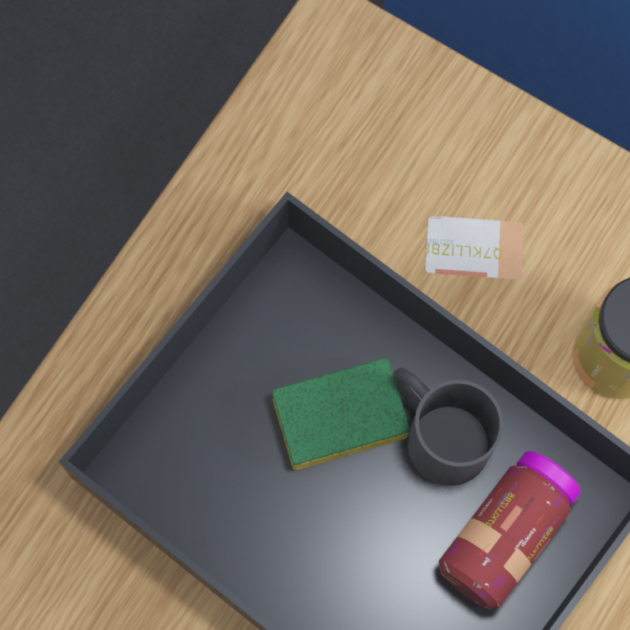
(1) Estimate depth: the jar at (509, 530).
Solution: Roughly 129 centimetres from the viewpoint.
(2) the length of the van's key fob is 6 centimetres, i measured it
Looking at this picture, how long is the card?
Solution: Around 9 centimetres long.
